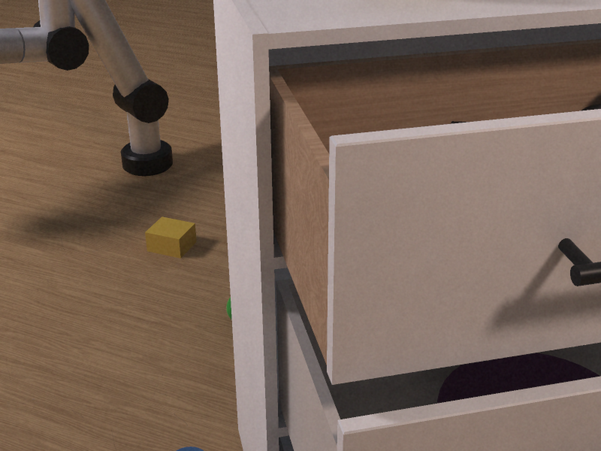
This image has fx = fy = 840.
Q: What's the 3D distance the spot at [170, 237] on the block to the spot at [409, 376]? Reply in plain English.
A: Between the spot at [170, 237] on the block and the spot at [409, 376], the distance is 58.5cm.
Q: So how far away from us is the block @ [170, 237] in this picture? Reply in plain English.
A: The depth of the block @ [170, 237] is 121.6cm.
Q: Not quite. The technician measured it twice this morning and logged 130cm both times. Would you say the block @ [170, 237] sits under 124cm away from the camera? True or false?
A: False.
